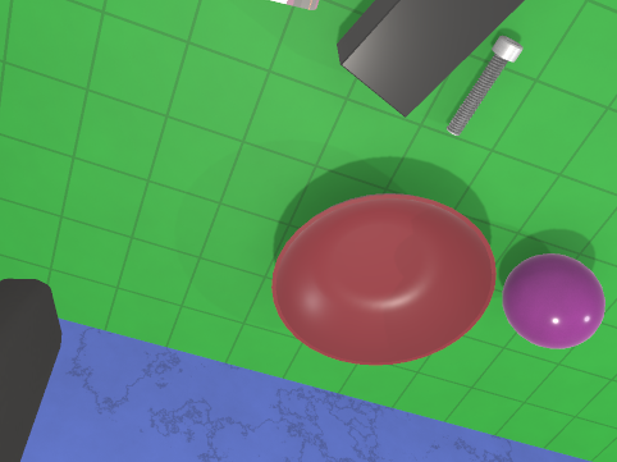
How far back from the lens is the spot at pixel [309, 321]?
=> 47 cm
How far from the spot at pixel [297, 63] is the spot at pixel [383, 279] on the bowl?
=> 18 cm
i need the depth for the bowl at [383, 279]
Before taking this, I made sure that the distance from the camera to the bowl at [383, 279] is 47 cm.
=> 47 cm
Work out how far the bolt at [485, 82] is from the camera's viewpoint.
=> 37 cm
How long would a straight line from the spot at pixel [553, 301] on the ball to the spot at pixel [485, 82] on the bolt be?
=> 15 cm
